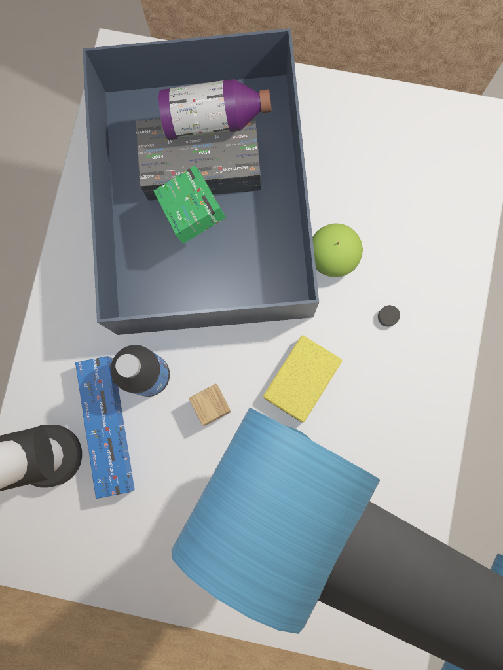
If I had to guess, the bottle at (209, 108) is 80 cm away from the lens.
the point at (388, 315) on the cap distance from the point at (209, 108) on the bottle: 39.2 cm.
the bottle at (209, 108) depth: 89.7 cm.
